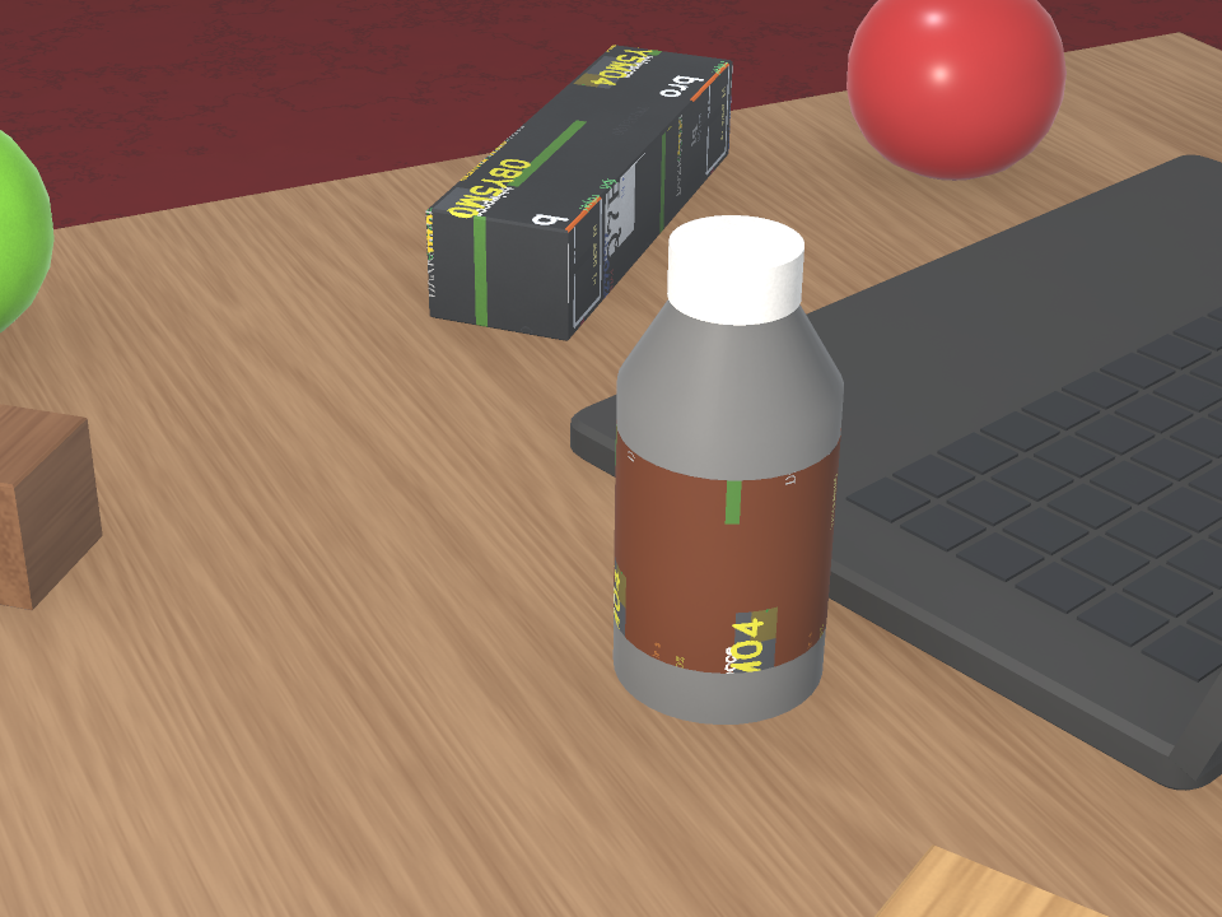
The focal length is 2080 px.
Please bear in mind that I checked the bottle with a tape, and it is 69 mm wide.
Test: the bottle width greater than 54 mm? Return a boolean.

True

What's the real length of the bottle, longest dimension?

About 164 mm.

